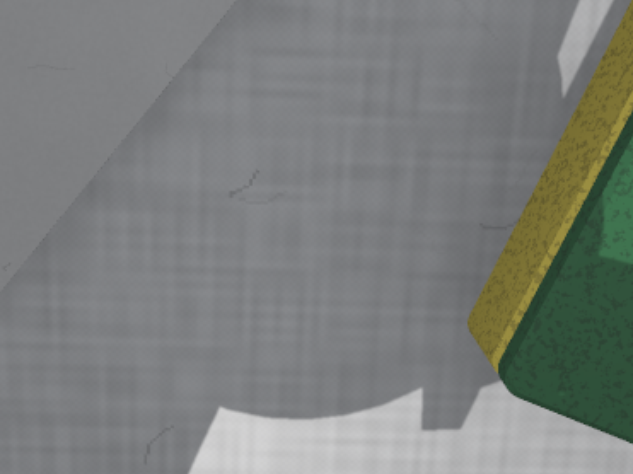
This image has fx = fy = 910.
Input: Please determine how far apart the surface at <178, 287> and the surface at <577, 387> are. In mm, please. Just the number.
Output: 65
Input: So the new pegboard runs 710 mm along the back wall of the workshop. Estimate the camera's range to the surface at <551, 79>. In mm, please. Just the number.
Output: 147
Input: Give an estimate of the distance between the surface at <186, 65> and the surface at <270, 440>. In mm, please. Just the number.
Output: 66
